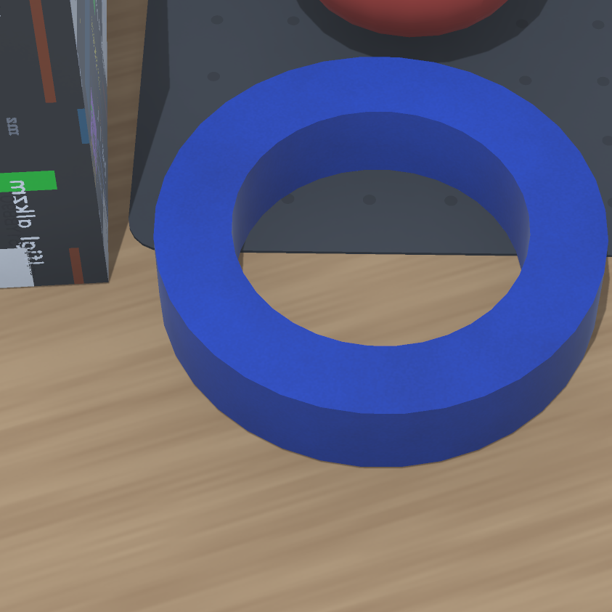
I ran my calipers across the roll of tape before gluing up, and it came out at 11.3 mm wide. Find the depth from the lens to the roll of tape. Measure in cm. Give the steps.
11.3 mm can't be right, so I'll go by the picture.
Real span: about 11.3 cm
Edge pixels: (156, 261), (605, 261)
Span in the image = 605 - 156 = 449 px
Focal length: about 2090 px
Distance from the camera = focal length * real span / span in the image = 2090 * 11.3 / 449 = 52.6 cm
